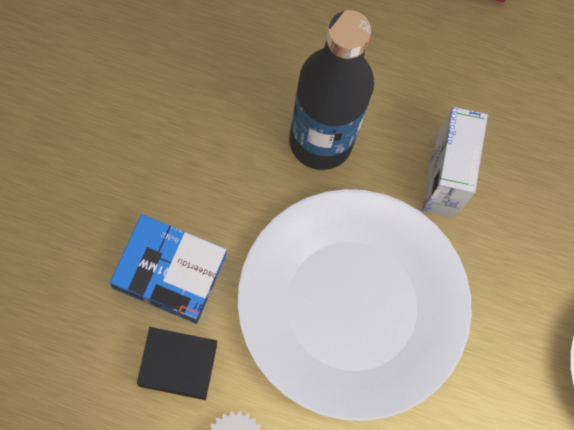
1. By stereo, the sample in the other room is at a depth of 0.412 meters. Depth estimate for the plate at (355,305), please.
0.898 meters
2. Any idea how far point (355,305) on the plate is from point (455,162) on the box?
0.153 meters
